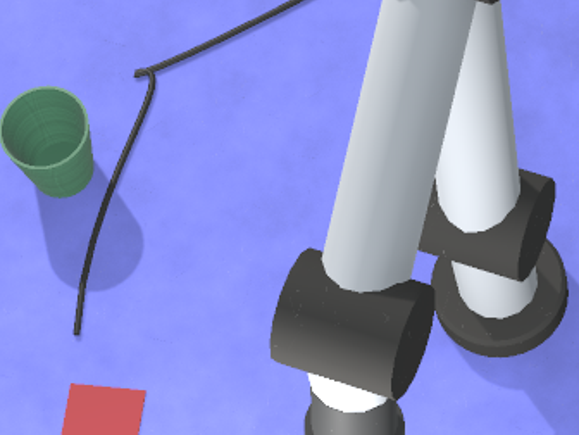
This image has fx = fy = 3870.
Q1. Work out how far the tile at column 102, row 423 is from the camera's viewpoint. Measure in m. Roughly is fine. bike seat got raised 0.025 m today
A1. roughly 3.5 m

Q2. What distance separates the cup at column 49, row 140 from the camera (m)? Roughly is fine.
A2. roughly 3.6 m

